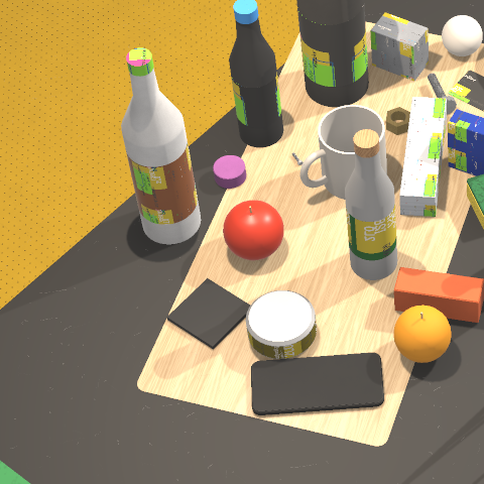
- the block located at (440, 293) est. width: 0.04 m.
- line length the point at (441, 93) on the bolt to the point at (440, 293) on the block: 0.36 m.
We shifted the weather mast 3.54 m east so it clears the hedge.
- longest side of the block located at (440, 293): 0.11 m.
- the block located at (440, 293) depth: 2.17 m.
